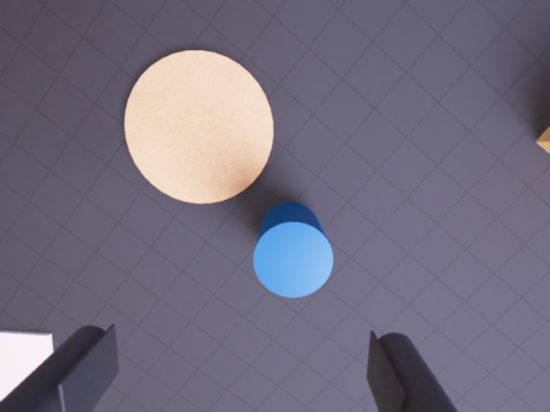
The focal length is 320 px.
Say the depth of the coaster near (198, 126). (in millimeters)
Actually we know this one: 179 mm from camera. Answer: 179 mm
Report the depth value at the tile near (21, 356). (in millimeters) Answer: 211 mm
